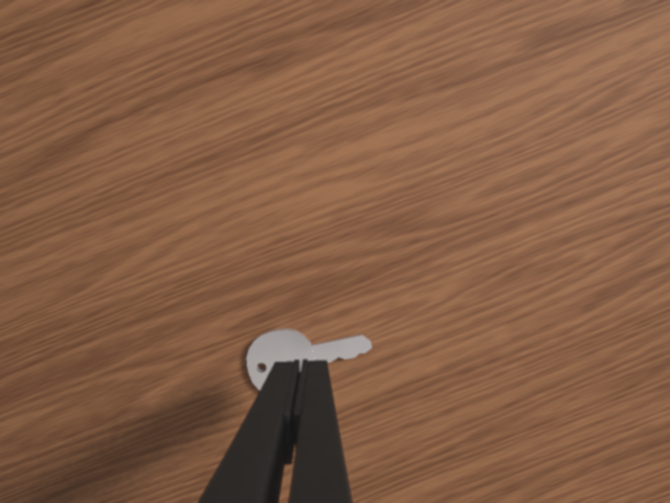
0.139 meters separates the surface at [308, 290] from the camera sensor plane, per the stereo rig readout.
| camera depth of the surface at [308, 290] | 0.139 meters. |
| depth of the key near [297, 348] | 0.138 meters. |
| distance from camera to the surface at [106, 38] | 0.129 meters. |
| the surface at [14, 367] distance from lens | 0.14 meters. |
